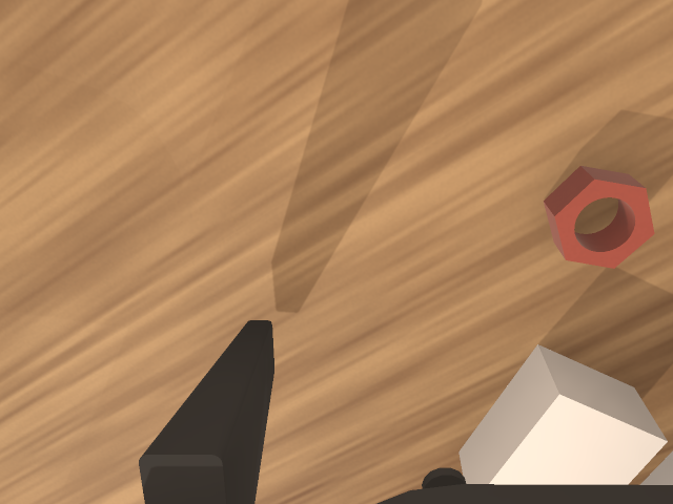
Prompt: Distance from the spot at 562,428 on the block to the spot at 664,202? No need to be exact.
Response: 5 cm

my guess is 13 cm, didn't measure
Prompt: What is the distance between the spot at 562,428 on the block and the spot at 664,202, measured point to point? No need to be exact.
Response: 5 cm

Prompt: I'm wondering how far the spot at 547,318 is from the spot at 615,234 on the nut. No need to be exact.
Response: 2 cm

